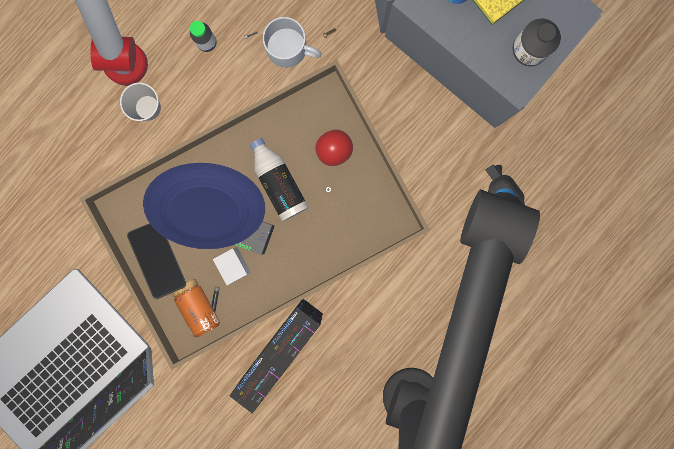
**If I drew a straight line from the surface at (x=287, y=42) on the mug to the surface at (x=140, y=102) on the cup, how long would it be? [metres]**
0.34

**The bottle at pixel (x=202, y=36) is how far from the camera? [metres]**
1.94

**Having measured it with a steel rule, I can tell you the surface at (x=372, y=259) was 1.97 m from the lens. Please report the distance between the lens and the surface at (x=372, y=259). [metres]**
1.97

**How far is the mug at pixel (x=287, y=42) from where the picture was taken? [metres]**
2.05

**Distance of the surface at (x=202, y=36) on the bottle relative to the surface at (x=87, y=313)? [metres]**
0.63

